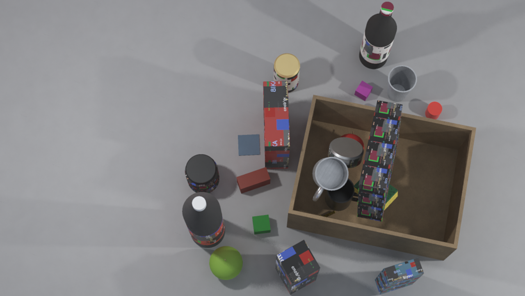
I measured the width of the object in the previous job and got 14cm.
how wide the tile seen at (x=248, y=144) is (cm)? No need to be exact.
Around 5cm, I'd say.

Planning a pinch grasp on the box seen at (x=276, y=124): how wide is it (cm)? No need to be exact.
Around 6cm, I'd say.

